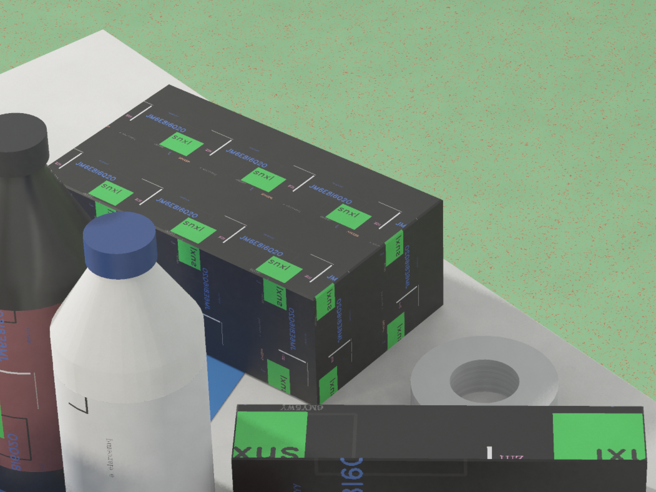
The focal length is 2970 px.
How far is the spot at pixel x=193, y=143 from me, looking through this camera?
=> Approximately 4.7 feet
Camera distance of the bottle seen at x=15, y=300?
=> Approximately 4.1 feet
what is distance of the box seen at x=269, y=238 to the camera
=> Approximately 4.5 feet
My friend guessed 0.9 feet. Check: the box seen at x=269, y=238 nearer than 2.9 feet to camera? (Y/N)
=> N
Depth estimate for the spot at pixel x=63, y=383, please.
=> Approximately 4.1 feet
